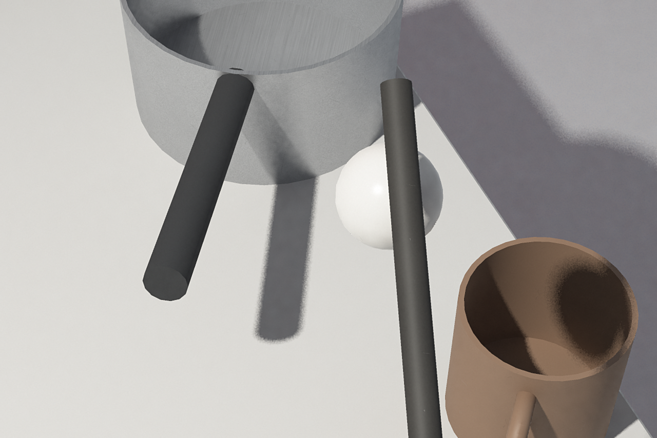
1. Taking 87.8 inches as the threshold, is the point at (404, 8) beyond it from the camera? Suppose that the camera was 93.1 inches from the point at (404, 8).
yes
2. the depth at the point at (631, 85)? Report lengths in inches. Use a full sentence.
The camera is separated from the point at (631, 85) by 88.9 inches.
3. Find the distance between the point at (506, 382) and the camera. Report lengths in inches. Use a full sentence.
Along the camera's viewing axis, the point at (506, 382) is 31.2 inches out.
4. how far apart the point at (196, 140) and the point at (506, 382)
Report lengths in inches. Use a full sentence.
Measured in 3D, the distance from the point at (196, 140) to the point at (506, 382) is 9.1 inches.
